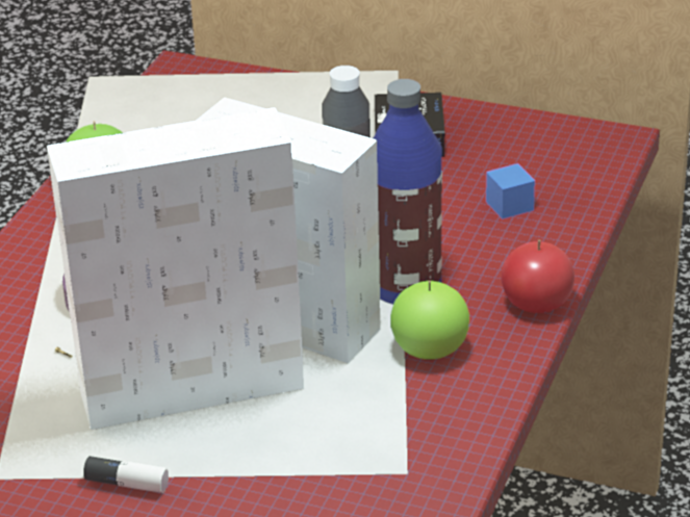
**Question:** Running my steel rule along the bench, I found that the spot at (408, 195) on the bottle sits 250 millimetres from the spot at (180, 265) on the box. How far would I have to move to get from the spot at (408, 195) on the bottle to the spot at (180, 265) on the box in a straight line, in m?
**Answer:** 0.25 meters

